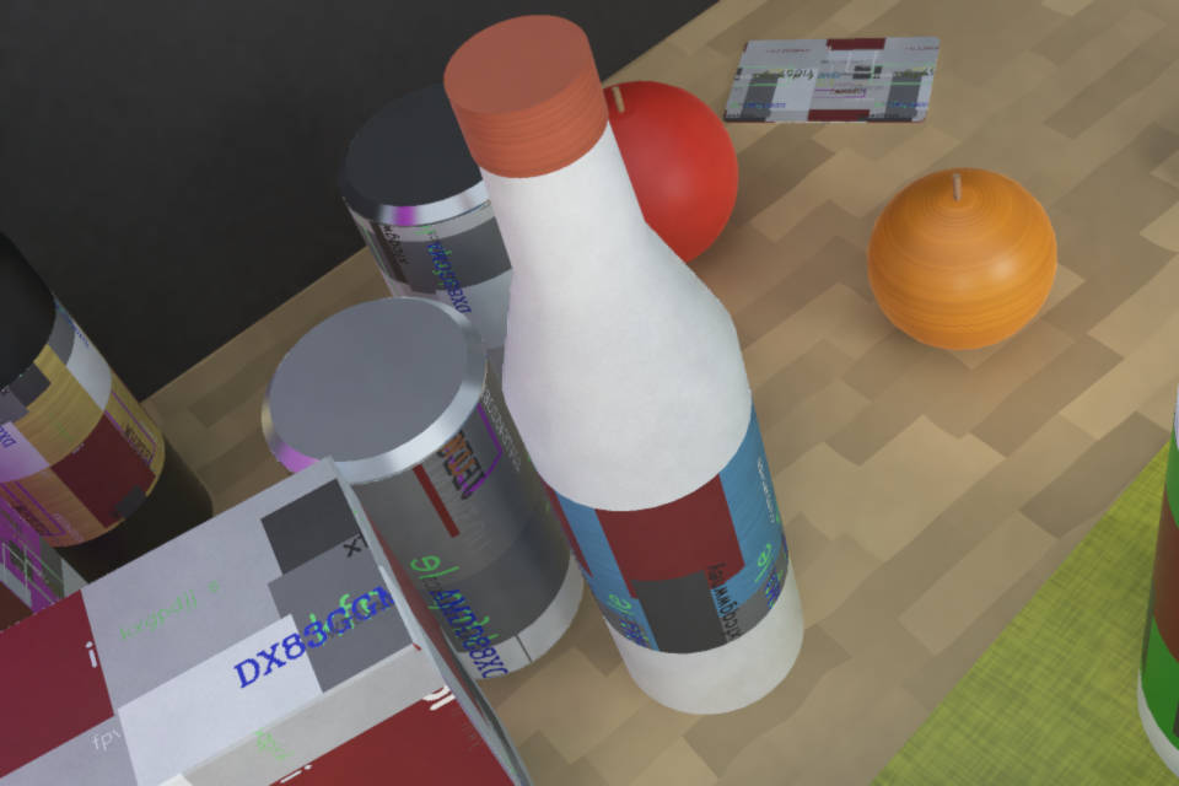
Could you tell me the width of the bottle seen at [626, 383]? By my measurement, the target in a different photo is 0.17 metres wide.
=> 0.058 metres
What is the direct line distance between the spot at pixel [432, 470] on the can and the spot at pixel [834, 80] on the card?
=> 0.313 metres
